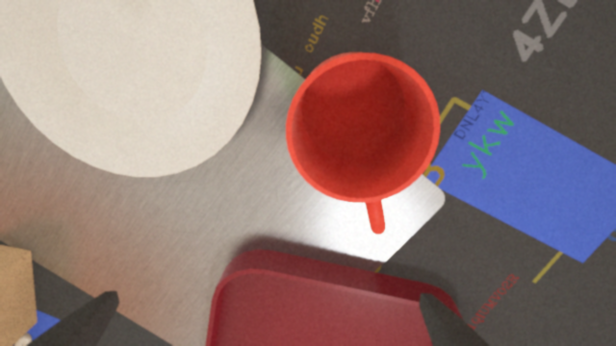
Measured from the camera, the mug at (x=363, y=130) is 0.256 m away.
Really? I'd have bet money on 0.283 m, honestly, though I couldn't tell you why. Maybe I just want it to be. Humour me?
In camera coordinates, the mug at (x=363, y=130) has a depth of 0.256 m.
